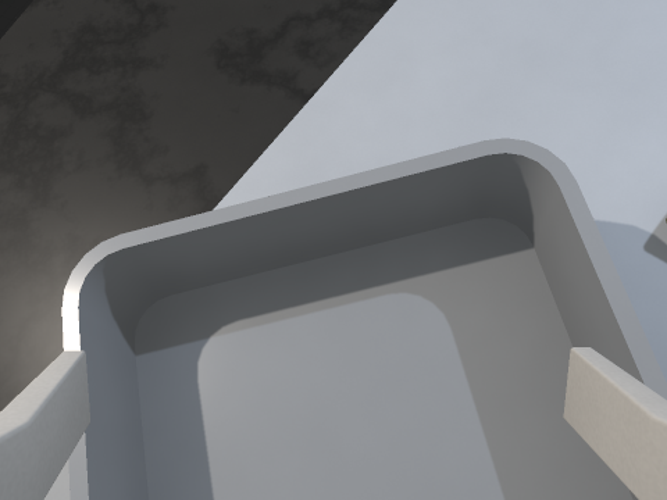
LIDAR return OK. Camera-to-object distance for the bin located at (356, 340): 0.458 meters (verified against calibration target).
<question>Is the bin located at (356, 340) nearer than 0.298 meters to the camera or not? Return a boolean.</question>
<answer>false</answer>
